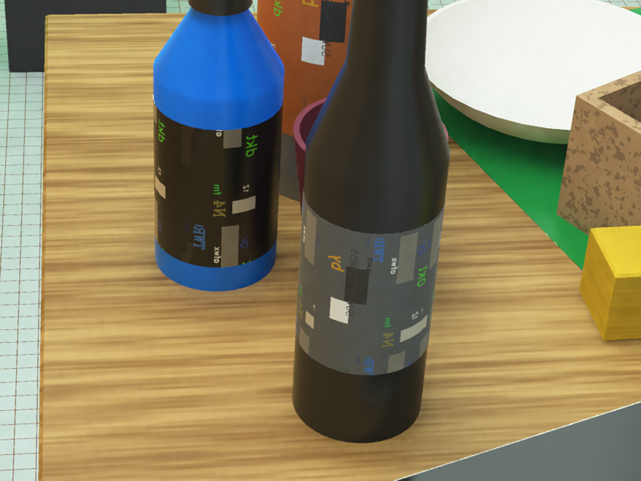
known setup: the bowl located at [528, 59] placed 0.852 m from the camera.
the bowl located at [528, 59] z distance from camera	0.852 m
